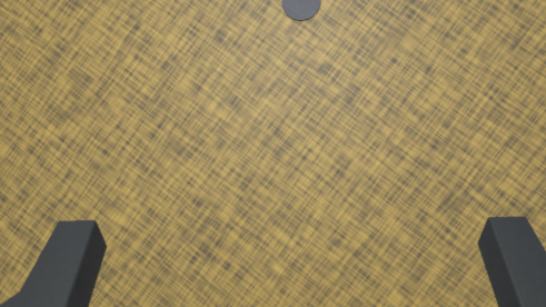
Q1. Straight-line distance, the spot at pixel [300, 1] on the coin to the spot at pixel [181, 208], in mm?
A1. 158 mm

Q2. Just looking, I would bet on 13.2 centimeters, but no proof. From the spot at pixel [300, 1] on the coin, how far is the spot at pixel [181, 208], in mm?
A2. 158 mm

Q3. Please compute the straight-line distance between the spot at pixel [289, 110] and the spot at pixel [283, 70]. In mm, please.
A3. 27 mm

